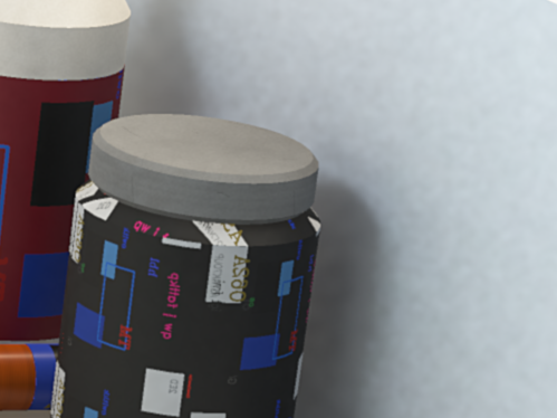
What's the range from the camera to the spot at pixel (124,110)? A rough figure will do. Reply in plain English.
I'd say 110 cm.
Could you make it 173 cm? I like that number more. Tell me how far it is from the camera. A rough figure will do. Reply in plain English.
110 cm from the camera.
